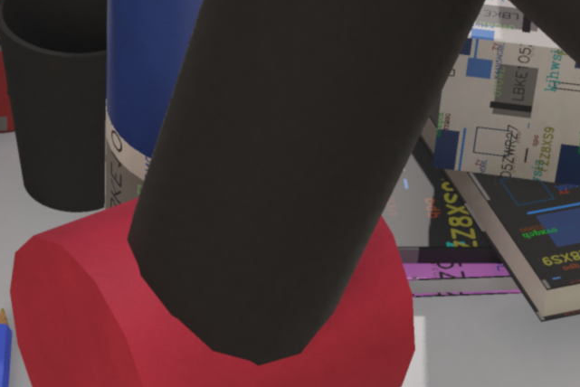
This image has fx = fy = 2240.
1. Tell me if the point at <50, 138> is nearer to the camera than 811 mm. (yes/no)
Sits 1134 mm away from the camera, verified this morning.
no
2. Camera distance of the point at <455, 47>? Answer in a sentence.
In camera coordinates, the point at <455, 47> has a depth of 672 mm.
